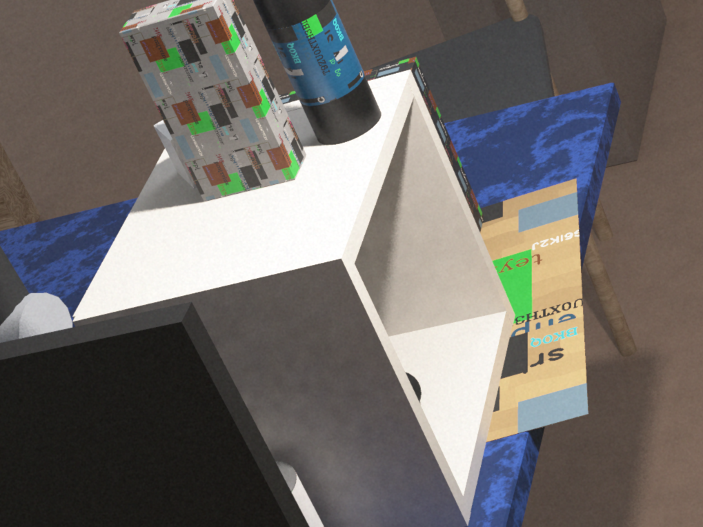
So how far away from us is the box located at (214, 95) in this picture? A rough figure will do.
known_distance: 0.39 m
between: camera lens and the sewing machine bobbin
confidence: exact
1.55 m.

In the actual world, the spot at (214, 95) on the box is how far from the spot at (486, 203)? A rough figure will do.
0.53 m.

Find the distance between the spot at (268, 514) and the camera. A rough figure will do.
1.17 m.

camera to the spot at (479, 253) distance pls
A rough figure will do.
1.75 m.

